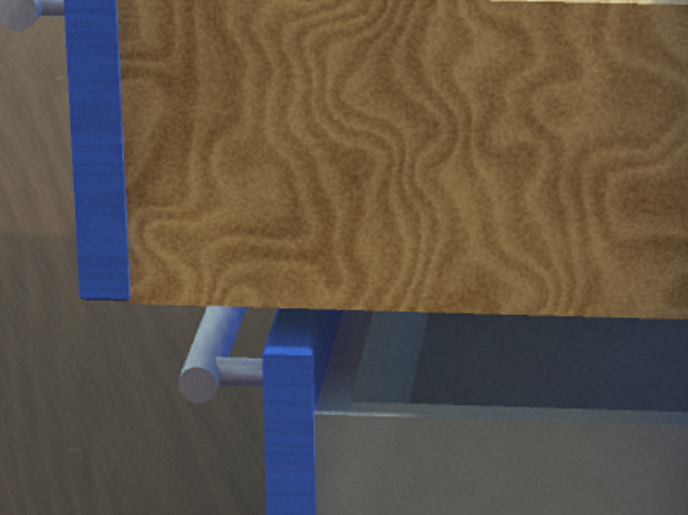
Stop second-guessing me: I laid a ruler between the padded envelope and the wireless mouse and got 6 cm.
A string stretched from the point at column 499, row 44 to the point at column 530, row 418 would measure 10 cm.
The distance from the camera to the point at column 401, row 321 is 86 cm.
